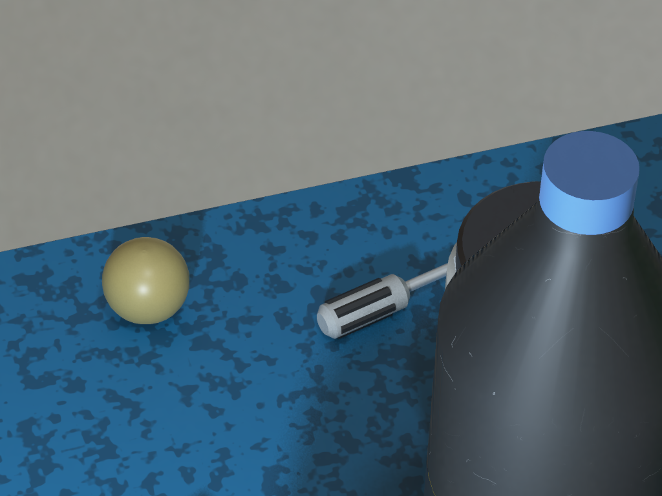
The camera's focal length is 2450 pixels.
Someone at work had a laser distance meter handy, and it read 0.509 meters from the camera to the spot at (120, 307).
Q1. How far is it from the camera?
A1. 0.509 meters

